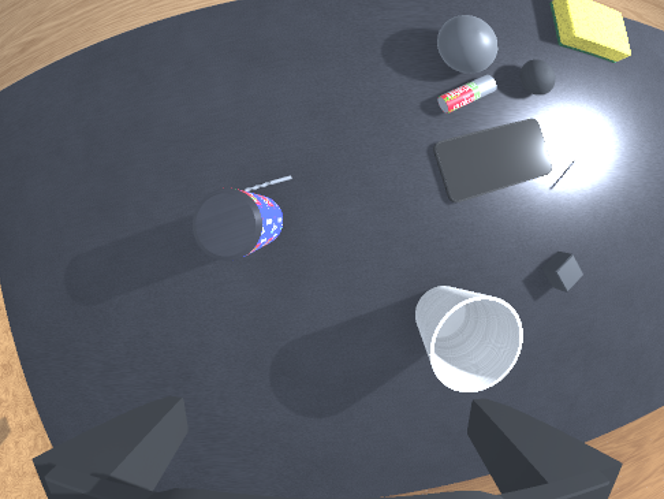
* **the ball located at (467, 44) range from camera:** 30.9cm
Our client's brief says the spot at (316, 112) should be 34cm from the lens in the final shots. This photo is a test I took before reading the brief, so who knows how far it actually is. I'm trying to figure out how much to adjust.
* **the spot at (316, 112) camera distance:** 37.3cm
